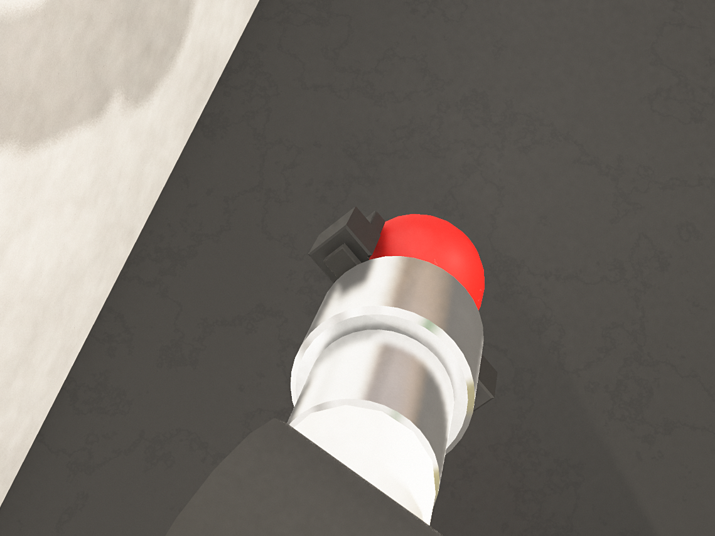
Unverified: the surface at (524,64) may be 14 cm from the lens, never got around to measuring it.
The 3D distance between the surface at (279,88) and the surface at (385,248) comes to 45.8 cm.
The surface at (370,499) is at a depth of 35.5 cm.
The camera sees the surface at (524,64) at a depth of 102 cm.
